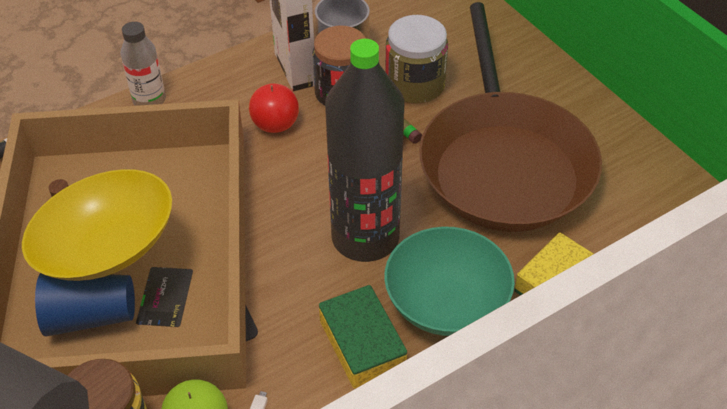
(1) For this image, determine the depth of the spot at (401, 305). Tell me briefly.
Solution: Maybe 1.155 m.
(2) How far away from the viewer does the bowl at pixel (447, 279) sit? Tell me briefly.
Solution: The bowl at pixel (447, 279) sits about 1.203 m away.
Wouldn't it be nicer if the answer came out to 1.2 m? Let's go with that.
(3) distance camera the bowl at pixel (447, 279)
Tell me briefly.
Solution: Depth: 1.203 m.
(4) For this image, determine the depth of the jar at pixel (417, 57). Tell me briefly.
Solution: Its depth is about 1.345 m.
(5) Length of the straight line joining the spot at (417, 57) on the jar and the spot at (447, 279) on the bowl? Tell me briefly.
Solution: ~0.329 m
